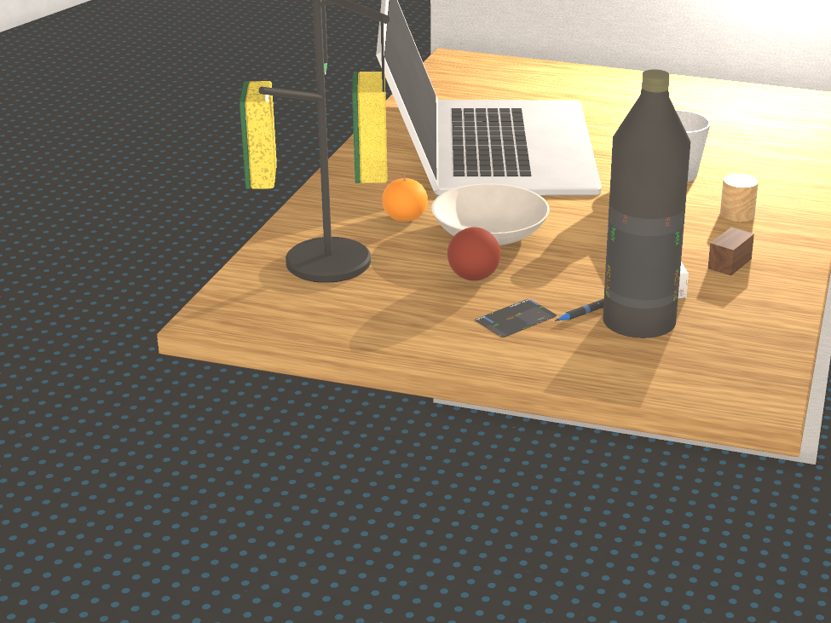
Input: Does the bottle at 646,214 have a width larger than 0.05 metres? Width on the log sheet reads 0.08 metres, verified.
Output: yes
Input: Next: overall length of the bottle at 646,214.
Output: 0.3 metres
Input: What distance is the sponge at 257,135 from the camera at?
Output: 1.6 metres
